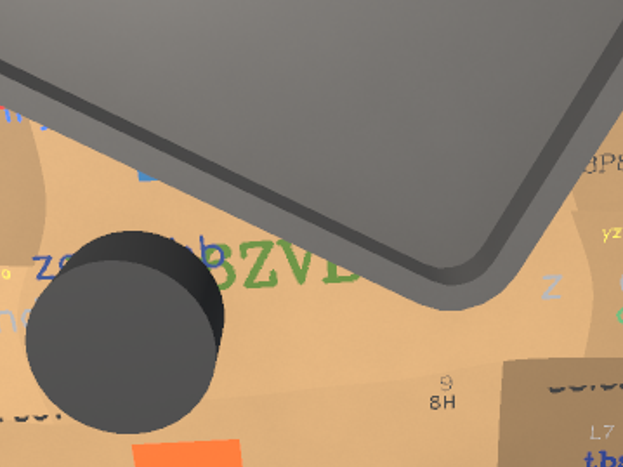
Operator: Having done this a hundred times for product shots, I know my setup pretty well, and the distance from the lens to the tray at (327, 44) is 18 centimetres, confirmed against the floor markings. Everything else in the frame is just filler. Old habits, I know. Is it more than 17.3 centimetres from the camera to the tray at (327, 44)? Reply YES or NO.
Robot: YES
